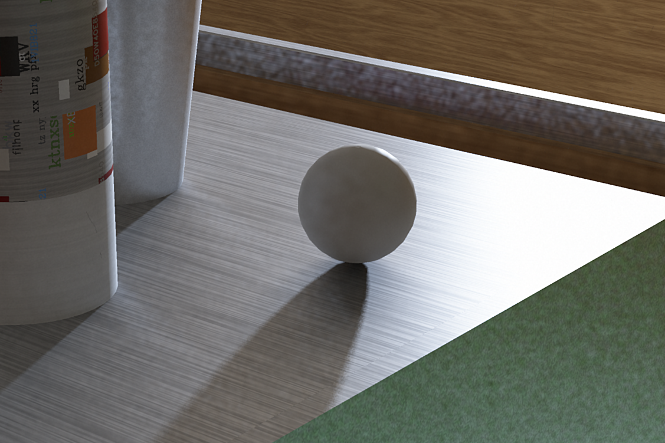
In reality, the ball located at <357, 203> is 4 cm wide.
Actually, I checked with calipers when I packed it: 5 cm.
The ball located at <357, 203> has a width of 5 cm.
